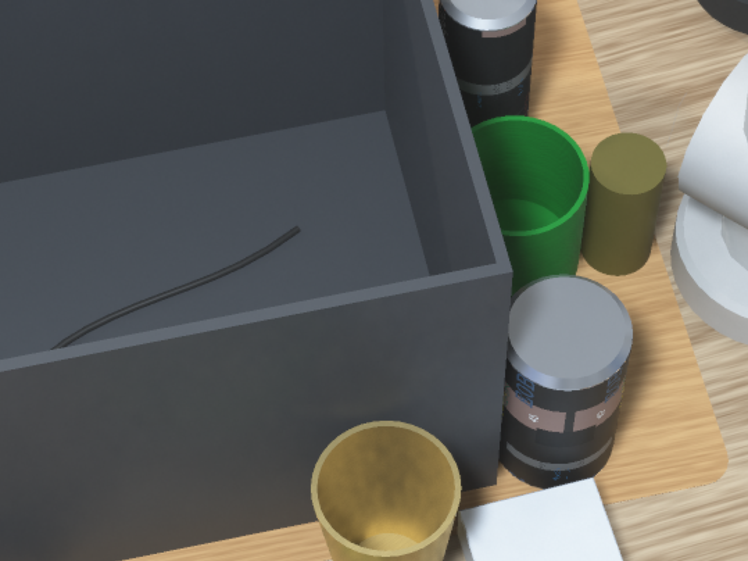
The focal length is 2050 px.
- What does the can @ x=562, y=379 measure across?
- 60 millimetres or so.
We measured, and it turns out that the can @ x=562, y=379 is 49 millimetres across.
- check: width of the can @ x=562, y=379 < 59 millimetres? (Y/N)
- Y
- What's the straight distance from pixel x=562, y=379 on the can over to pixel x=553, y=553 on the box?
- 86 millimetres
